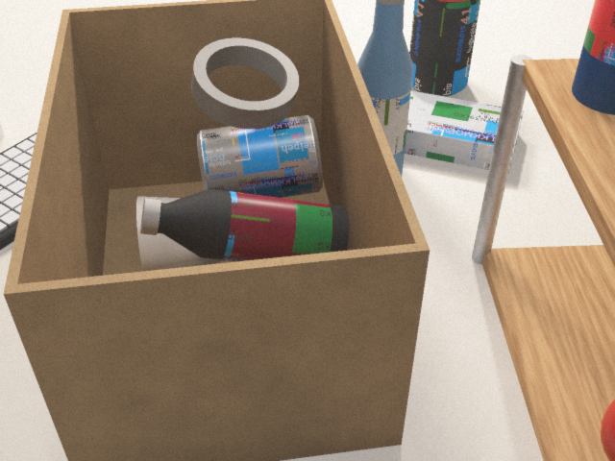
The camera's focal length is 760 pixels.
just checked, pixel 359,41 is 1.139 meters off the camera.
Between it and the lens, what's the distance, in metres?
The camera is 1.139 meters from pixel 359,41.
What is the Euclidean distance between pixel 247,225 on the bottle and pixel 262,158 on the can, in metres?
Straight line: 0.084 meters.
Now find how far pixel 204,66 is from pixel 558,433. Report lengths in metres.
It comes to 0.441 meters.
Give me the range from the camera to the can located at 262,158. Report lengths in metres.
Depth: 0.686 meters.
